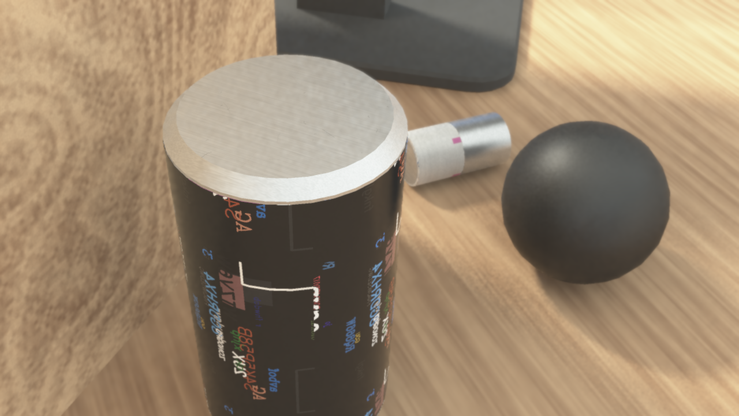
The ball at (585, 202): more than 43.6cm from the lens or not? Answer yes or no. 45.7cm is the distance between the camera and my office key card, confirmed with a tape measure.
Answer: no
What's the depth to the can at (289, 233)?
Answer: about 19.9cm
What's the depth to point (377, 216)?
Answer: about 21.1cm
